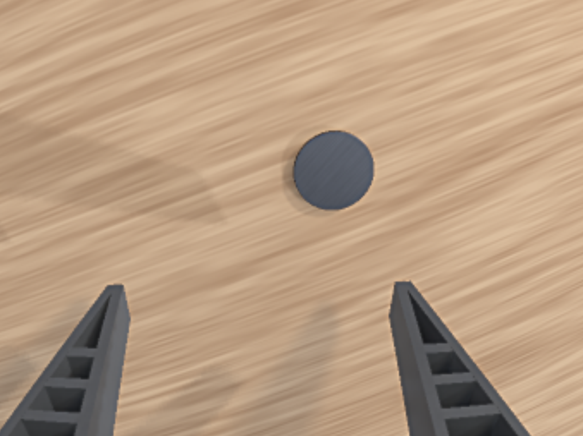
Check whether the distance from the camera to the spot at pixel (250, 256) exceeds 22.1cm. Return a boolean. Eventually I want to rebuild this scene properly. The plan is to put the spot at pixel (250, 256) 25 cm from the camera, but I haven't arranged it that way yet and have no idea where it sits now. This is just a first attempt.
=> False.
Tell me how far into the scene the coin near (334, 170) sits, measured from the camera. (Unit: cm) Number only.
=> 17.7
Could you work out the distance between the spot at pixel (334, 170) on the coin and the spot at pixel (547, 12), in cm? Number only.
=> 7.8
